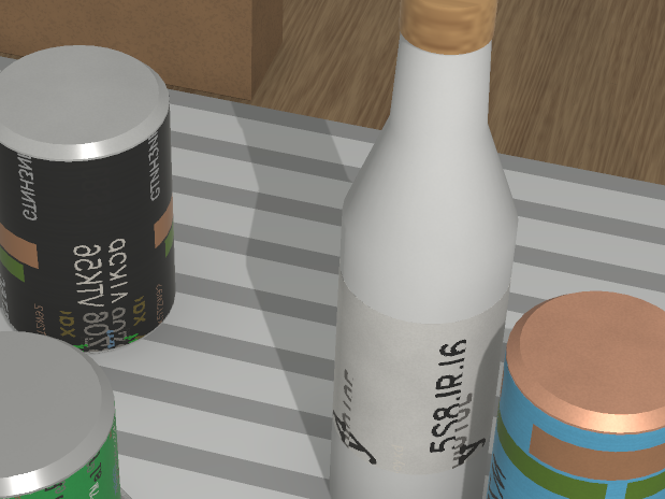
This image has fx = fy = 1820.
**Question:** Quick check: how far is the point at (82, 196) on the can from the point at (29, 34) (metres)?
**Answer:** 1.635 meters

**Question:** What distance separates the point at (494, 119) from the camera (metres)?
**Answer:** Approximately 2.251 meters.

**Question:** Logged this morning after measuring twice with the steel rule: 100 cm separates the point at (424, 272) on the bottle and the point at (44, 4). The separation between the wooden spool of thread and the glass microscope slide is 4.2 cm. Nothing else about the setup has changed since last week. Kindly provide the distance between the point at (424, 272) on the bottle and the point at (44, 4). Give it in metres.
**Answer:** 1 meter

